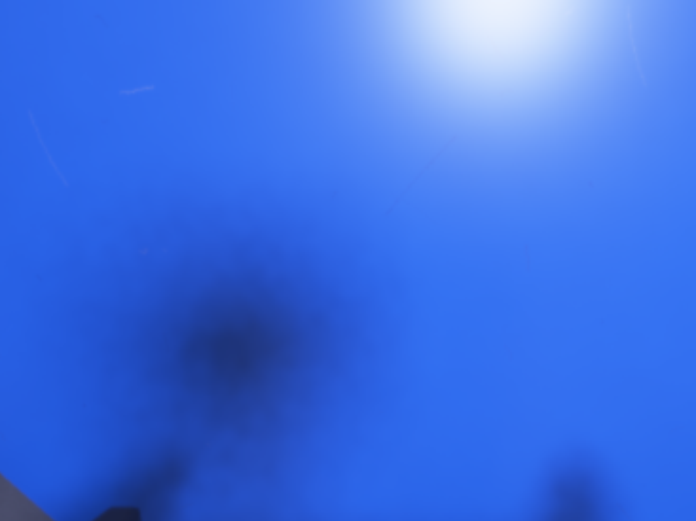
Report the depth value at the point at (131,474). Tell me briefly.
The distance between the lens and the point at (131,474) is 8.9 inches.
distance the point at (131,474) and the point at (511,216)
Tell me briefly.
Measured point to point, the point at (131,474) and the point at (511,216) are 6 inches apart.
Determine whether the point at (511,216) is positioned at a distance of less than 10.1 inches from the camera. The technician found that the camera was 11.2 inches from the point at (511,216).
no
